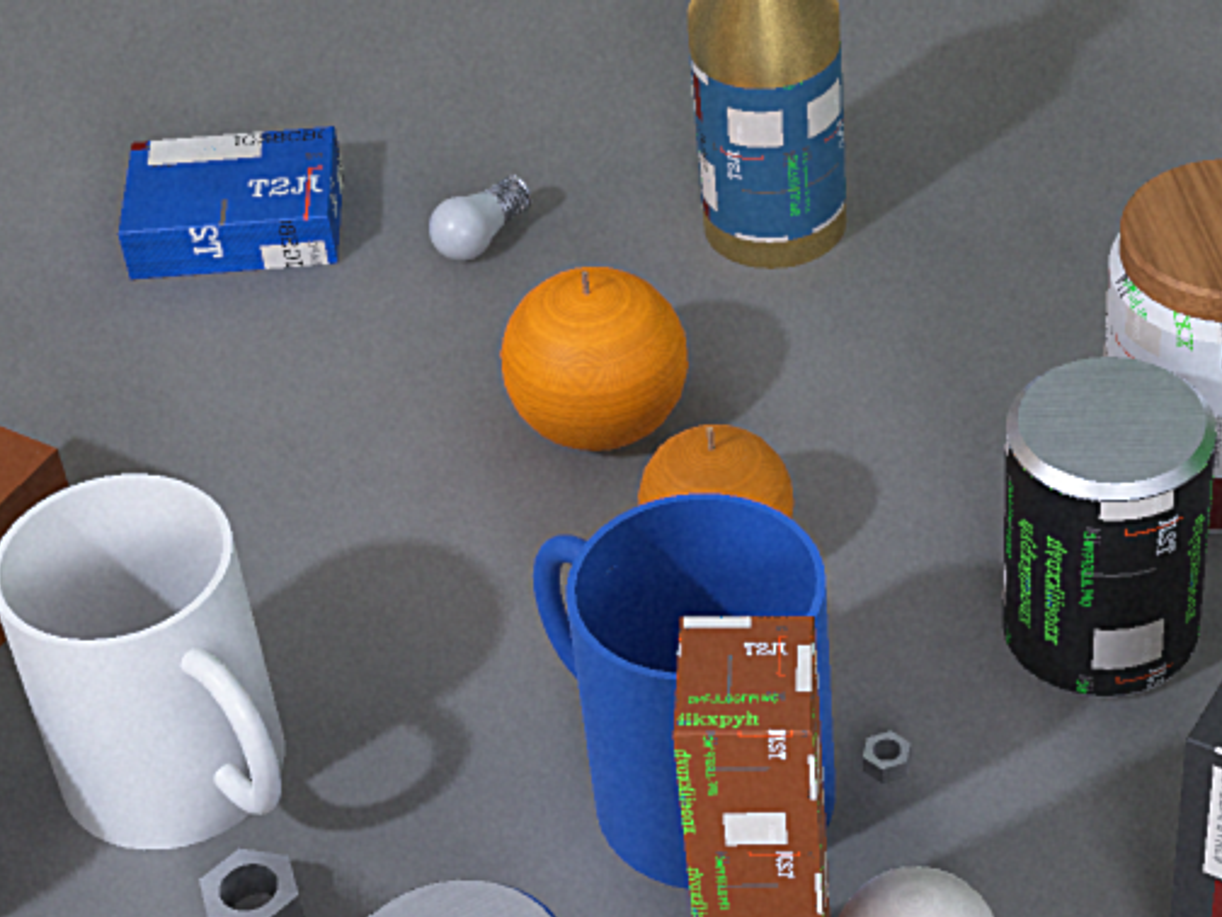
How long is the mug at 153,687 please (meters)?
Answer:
0.136 meters.
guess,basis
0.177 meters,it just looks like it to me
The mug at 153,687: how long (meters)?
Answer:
0.136 meters.
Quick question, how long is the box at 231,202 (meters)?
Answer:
0.096 meters.
